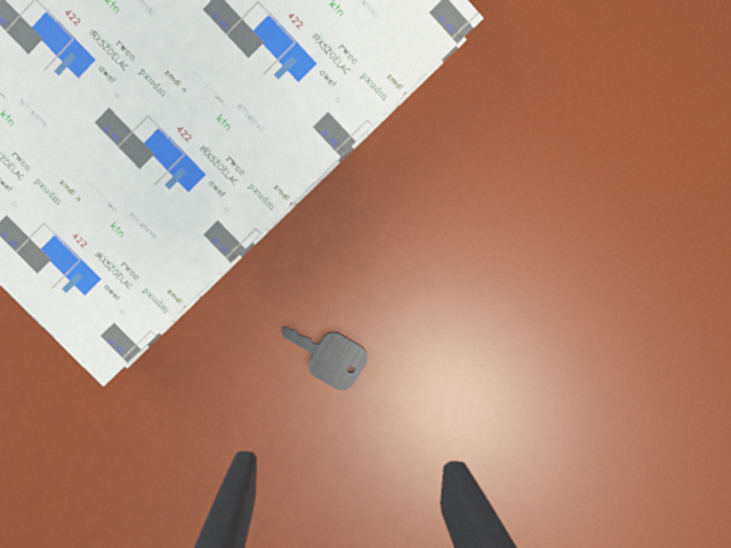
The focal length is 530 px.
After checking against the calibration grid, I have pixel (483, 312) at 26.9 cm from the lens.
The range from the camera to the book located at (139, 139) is 22.1 cm.
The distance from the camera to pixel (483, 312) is 26.9 cm.
